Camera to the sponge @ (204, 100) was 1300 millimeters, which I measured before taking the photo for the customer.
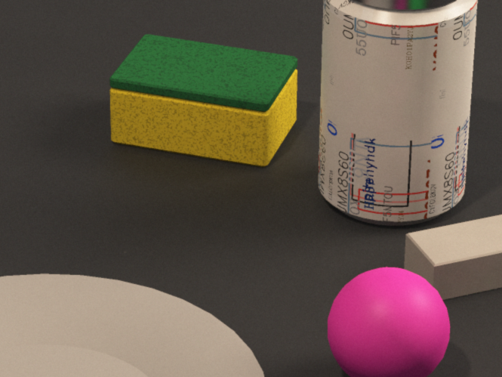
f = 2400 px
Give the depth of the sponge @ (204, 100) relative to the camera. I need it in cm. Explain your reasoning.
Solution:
Distance from the camera = 130.0 cm (given)
No estimate is needed, so the answer is 130.0 cm.
